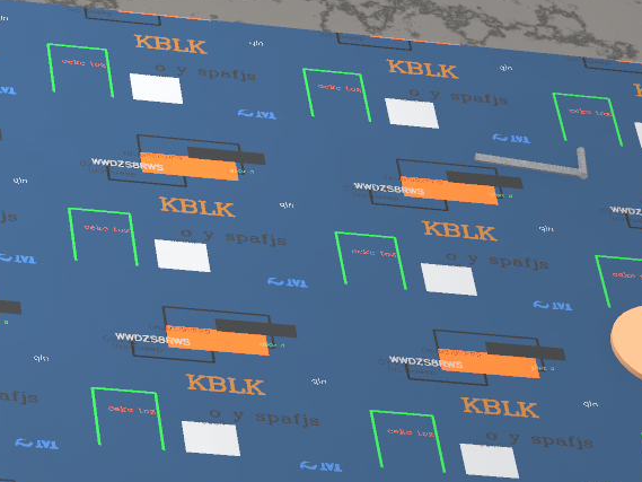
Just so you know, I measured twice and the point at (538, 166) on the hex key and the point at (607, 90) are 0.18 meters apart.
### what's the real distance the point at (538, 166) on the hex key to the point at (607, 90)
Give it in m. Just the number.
0.18

